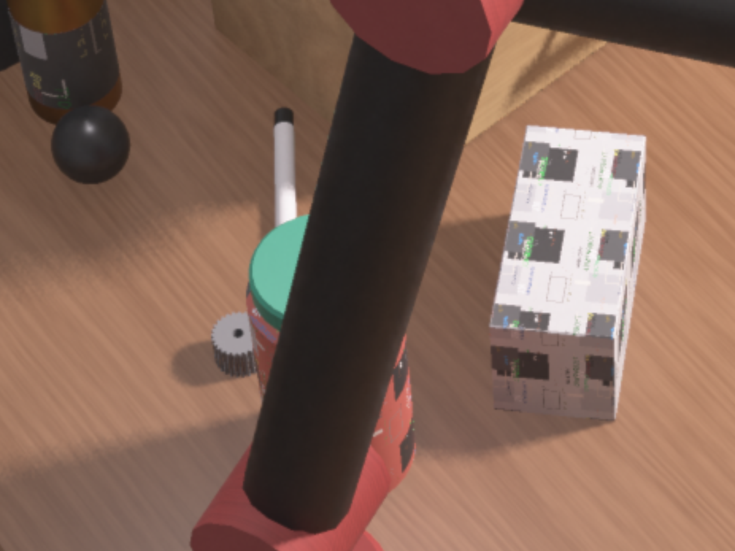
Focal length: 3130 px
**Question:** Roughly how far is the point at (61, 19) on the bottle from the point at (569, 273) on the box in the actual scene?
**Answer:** ~0.31 m

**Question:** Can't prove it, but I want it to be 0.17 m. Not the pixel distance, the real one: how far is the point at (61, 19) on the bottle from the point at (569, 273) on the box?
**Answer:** ~0.31 m

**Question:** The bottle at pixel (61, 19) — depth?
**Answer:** ~1.67 m

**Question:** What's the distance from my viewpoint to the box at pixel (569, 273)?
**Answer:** ~1.56 m

